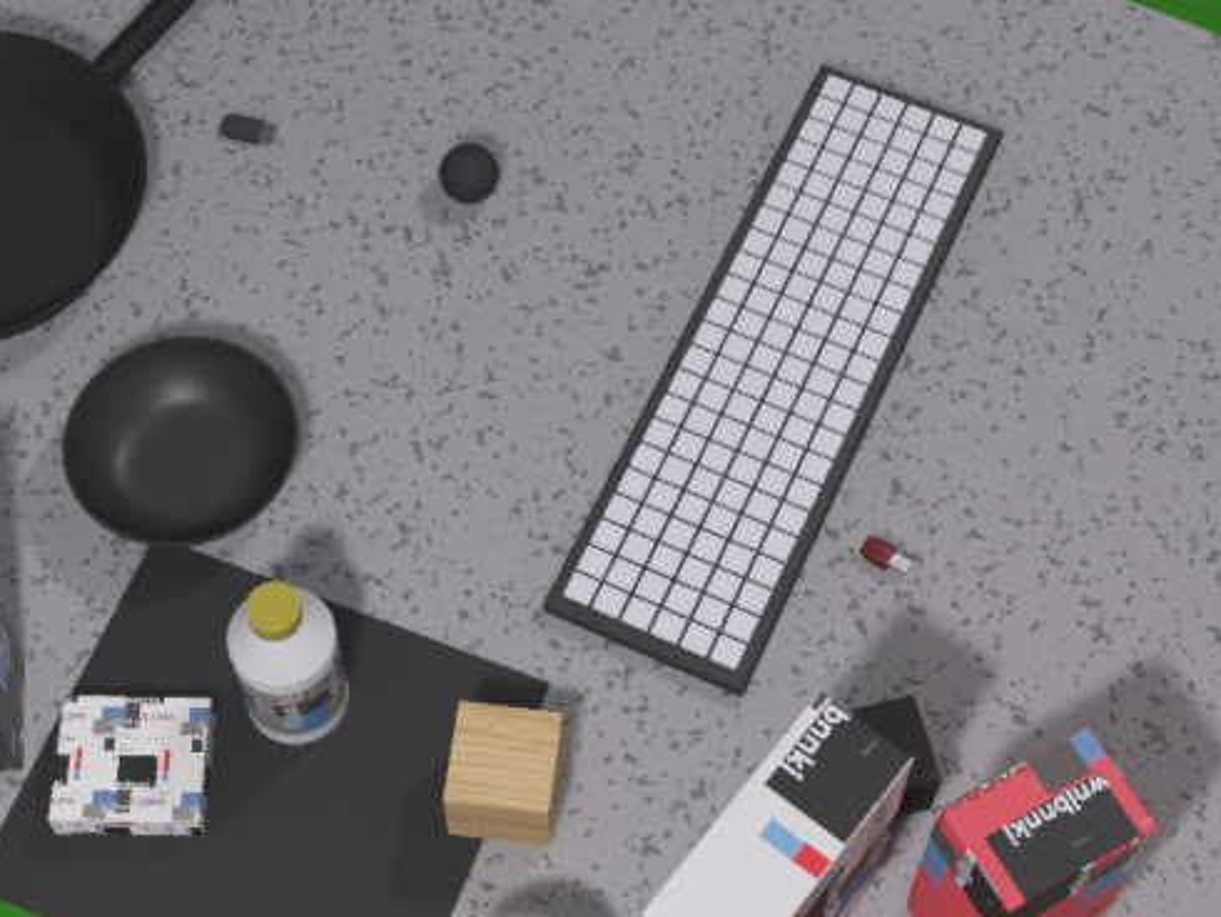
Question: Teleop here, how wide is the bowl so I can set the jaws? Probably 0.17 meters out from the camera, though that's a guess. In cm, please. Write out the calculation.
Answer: Depth ≈ 152.5 cm
Endpoints: (63, 442), (297, 442)
Span in pixels = 297 − 63 = 234 px
Focal length ≈ 2500 px
True span = depth × span in pixels ÷ focal length = 152.5 × 234 ÷ 2500 = 14.3 cm
